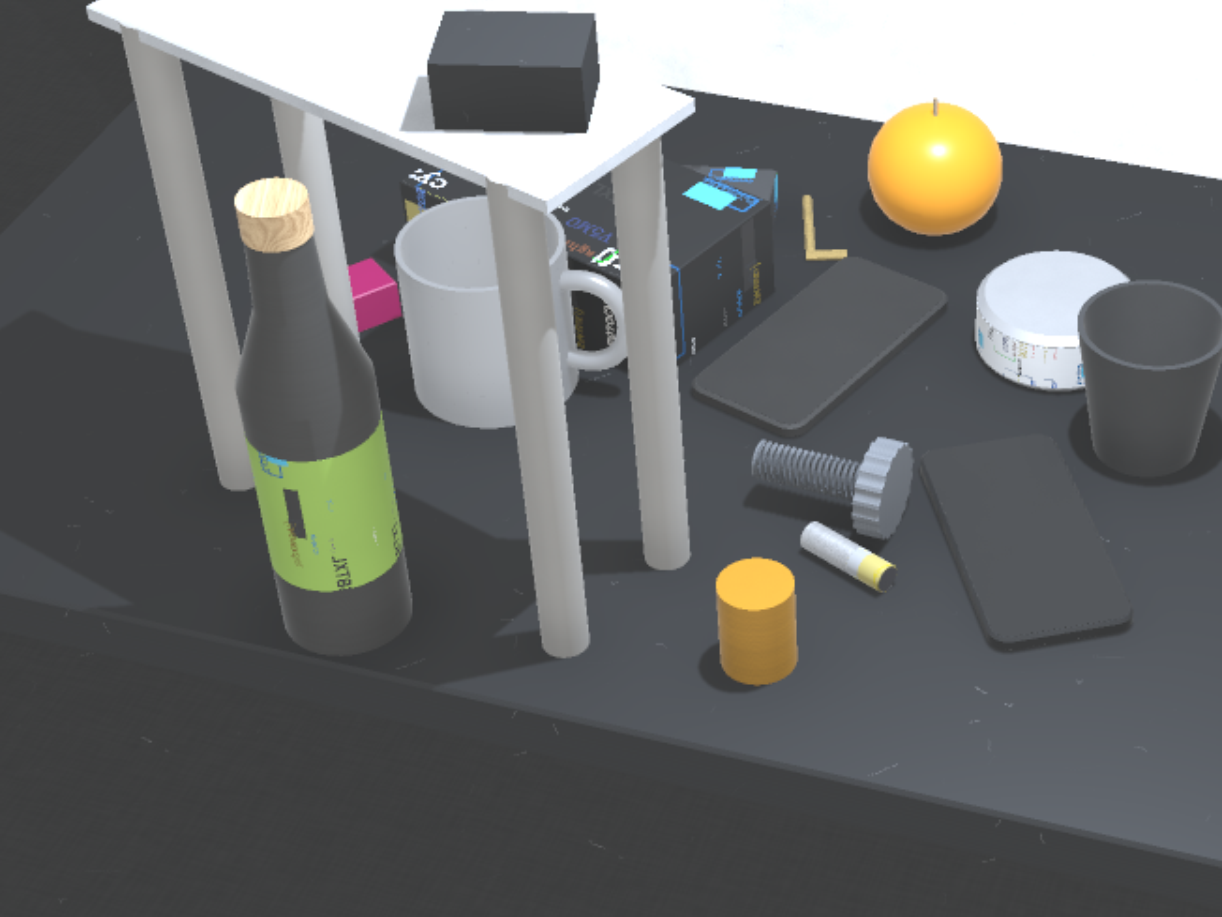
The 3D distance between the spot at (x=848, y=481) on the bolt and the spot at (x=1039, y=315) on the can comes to 16 centimeters.
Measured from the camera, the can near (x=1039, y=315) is 138.6 centimeters away.
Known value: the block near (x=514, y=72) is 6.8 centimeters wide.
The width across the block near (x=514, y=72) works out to 6.8 centimeters.
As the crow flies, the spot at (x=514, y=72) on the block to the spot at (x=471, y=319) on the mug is 26.2 centimeters.
